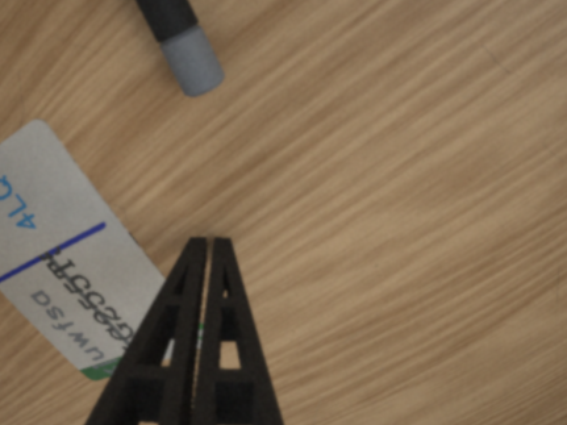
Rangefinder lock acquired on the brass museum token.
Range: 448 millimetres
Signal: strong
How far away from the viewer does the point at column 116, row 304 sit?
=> 142 millimetres
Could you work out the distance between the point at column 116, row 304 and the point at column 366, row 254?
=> 75 millimetres
